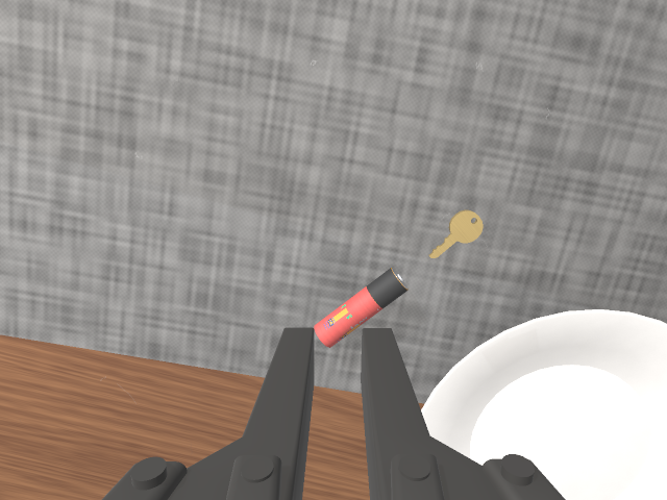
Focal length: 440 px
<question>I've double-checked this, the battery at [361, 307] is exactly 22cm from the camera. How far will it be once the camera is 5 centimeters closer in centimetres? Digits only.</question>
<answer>17</answer>
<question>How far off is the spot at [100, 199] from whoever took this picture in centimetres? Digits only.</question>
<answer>22.7</answer>
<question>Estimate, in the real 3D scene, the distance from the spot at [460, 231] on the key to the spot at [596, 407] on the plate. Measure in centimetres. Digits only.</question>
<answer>13.1</answer>
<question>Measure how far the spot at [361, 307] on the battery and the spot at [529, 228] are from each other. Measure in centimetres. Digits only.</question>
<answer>9.6</answer>
